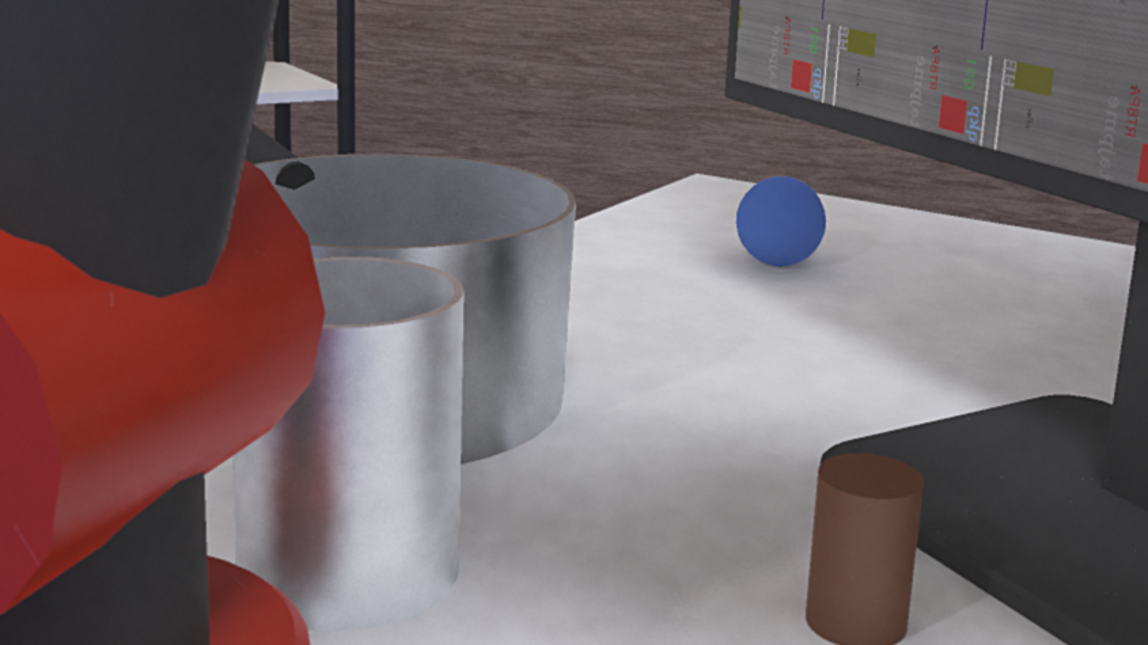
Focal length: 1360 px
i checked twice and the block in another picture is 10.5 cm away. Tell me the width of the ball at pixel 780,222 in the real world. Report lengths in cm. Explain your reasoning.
Distance from the camera ≈ 83.9 cm
Edges: (737, 221), (825, 221)
Apparent span = 825 − 737 = 88 px
True span = distance from the camera × apparent span / focal length = 83.9 × 88 / 1360 = 5.4 cm
